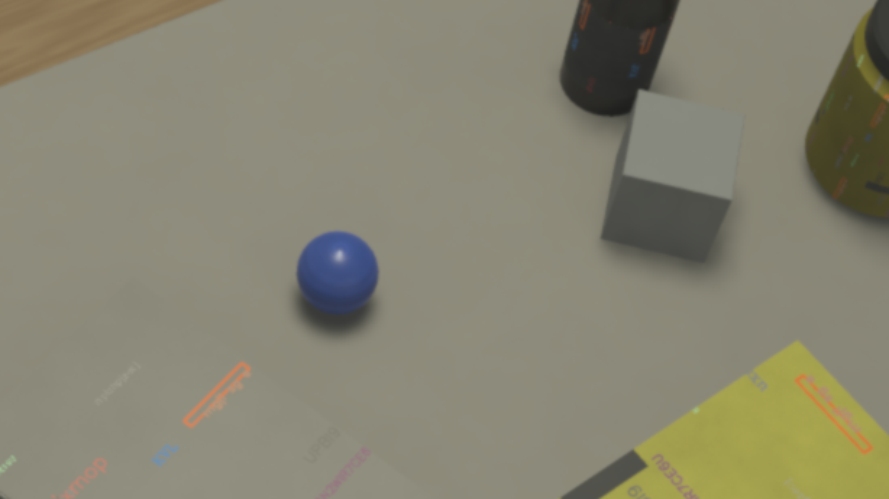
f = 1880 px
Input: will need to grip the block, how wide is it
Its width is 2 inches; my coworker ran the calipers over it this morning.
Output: You said it's 2 inches.
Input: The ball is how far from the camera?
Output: 30 inches.
